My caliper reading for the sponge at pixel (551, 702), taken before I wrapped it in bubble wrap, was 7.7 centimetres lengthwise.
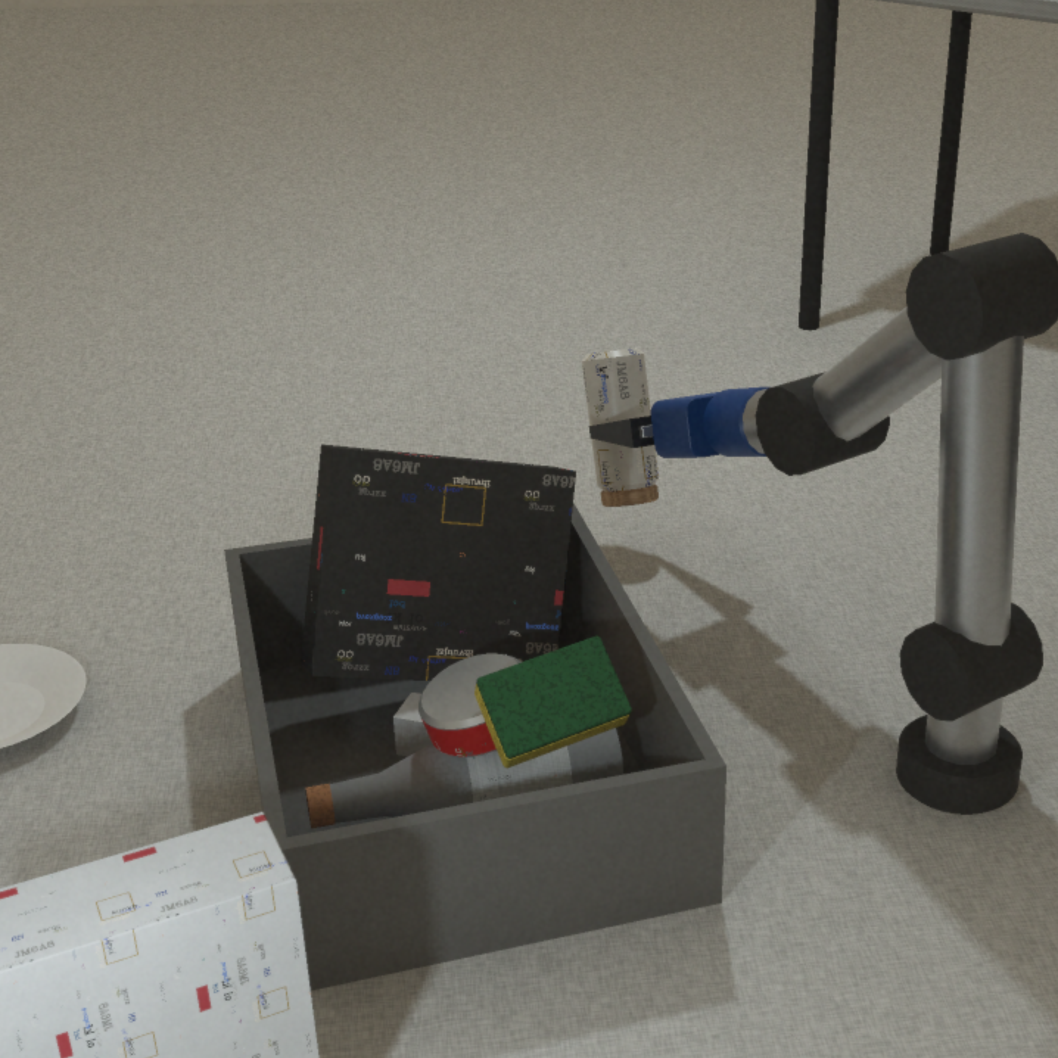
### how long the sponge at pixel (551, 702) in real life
7.7 centimetres

